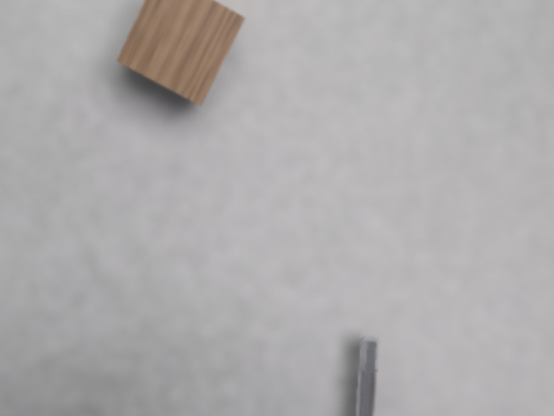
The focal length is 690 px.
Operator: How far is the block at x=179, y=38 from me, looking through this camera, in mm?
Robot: about 176 mm
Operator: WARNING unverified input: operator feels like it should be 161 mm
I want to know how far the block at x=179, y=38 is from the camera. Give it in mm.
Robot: about 176 mm
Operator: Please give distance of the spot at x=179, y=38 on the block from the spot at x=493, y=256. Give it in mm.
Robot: about 118 mm
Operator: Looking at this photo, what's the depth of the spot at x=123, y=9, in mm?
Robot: about 196 mm
